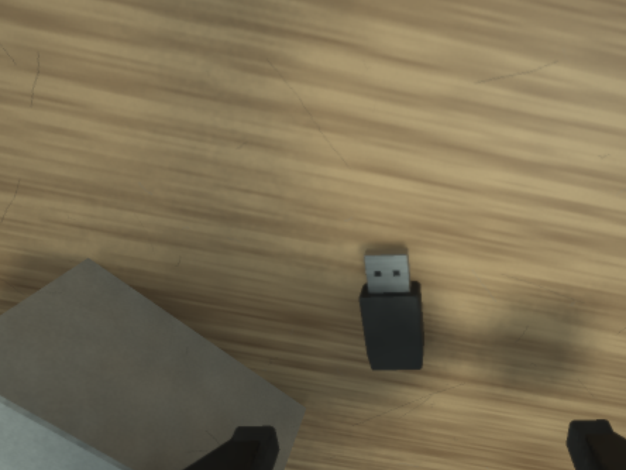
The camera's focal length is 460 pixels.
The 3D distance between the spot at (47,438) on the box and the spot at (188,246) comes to 2.2 inches.
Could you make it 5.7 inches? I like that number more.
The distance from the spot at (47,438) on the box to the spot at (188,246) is 2.2 inches.
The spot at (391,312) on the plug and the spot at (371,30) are 2.8 inches apart.
